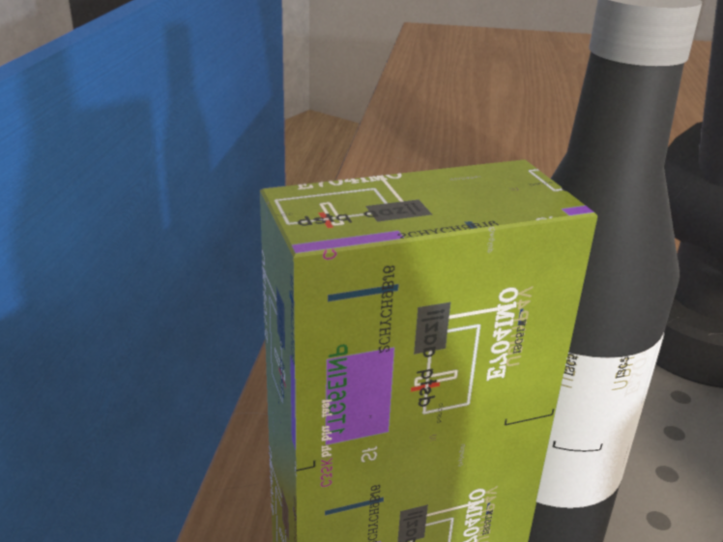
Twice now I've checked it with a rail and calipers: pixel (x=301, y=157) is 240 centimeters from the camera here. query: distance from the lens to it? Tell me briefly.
240 centimeters, as you mentioned.
